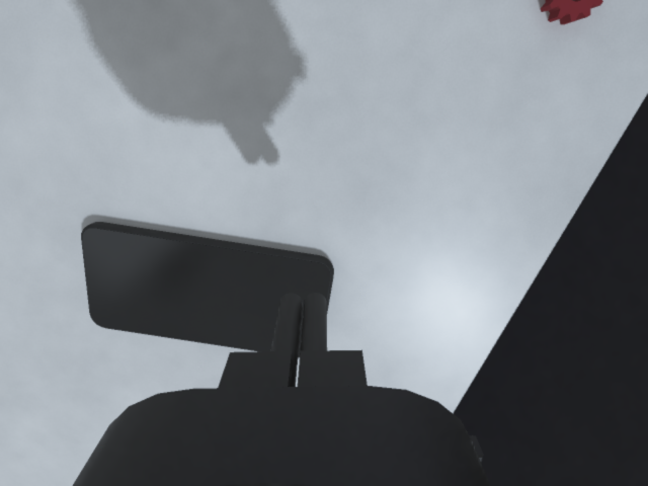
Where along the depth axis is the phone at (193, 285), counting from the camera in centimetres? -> ~23.7 cm
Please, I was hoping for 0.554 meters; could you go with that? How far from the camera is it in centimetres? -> ~23.7 cm
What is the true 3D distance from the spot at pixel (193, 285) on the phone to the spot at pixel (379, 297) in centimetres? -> ~11.9 cm
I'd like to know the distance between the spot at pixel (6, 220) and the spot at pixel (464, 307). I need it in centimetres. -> ~29.8 cm
